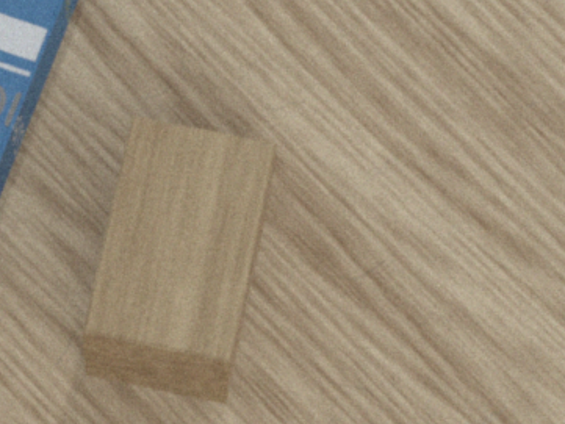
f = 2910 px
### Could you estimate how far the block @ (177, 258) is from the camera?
0.75 m.

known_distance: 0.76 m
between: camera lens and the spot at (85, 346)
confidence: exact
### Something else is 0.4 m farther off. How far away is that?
1.16 m.

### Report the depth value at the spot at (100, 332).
0.75 m.

